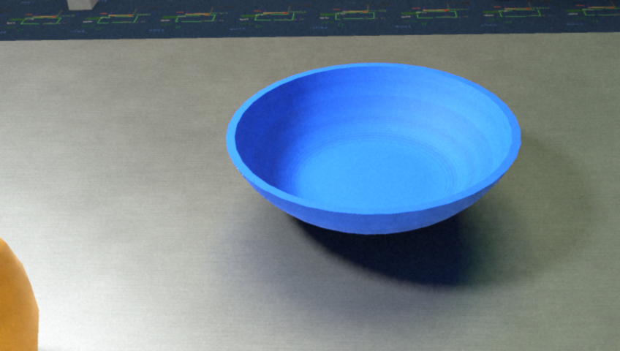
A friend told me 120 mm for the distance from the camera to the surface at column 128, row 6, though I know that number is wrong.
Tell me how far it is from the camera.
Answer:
2139 mm
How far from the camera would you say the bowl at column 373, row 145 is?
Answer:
313 mm
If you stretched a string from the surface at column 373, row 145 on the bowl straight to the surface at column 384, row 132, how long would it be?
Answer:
8 mm
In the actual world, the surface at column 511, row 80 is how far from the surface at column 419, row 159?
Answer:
86 mm
